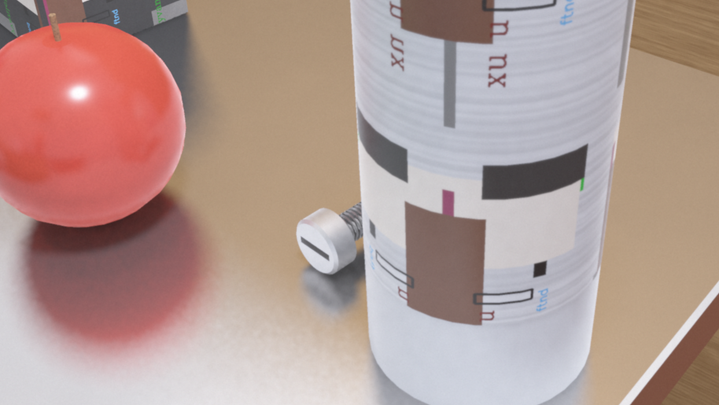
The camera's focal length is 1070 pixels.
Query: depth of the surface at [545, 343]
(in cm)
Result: 32.3
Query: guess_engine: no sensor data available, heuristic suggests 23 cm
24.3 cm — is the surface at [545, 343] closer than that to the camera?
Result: Nope.
